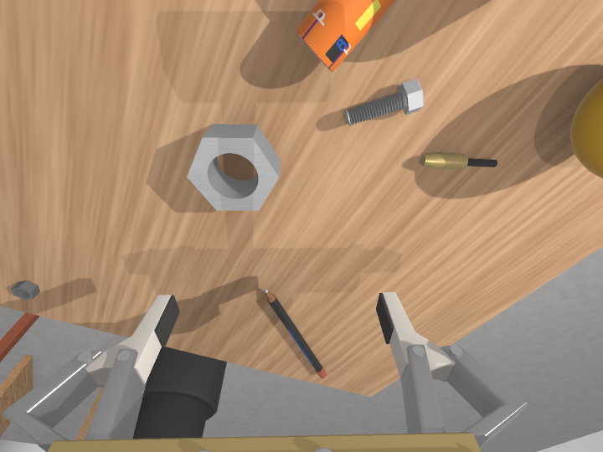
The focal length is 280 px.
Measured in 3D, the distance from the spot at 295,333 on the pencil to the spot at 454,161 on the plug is 175 mm.
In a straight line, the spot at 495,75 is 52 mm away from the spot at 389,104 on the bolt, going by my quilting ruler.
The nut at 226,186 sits 151 mm from the camera.
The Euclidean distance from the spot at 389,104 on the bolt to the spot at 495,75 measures 52 mm.
